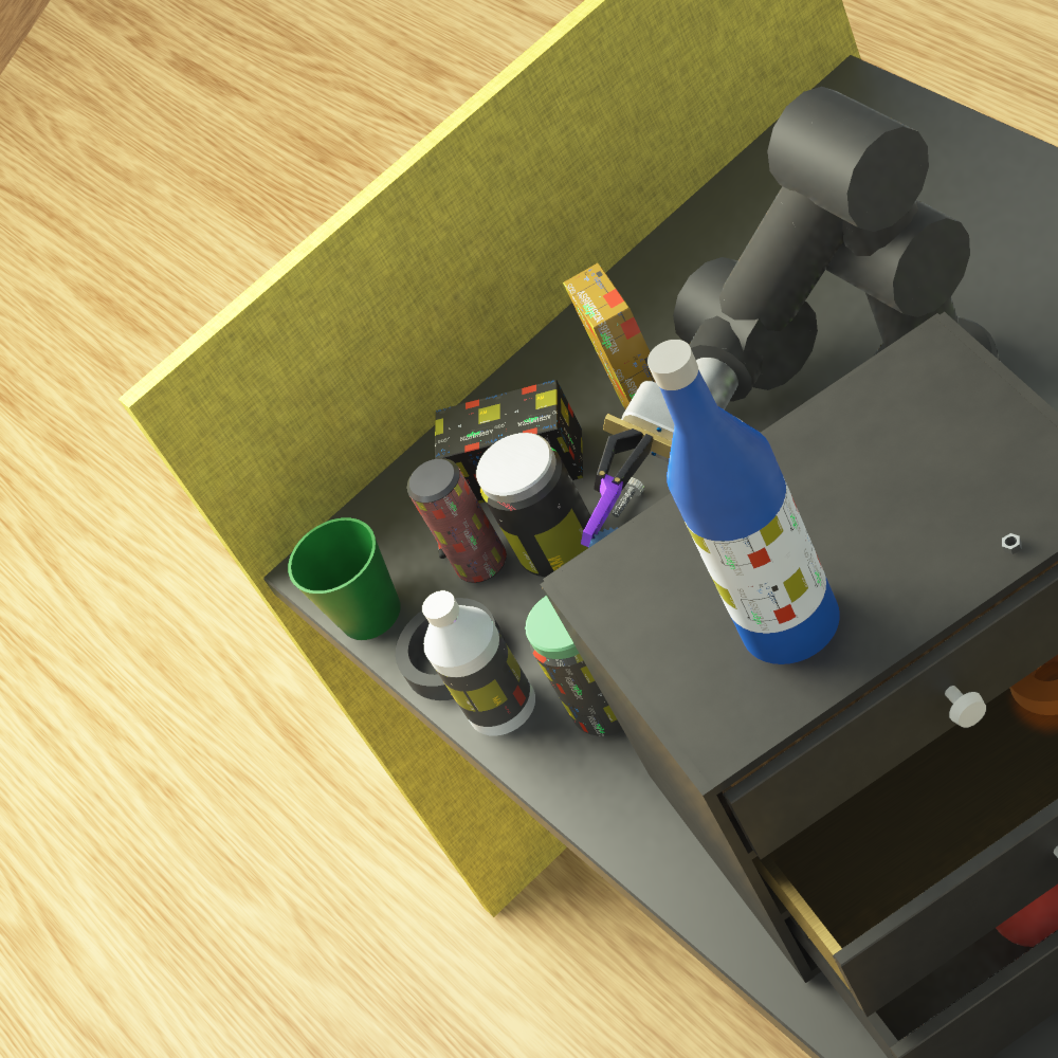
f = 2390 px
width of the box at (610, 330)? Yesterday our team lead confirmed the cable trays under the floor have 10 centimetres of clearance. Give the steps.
Distance from the camera ≈ 223.0 cm
Opposite edges: (594, 345), (636, 324)
Apparent size = √((636 − 594)² + (345 − 324)²) = 47 px
Actual size = distance from the camera × apparent size ÷ focal length = 223.0 × 47 ÷ 2390 = 4.4 cm
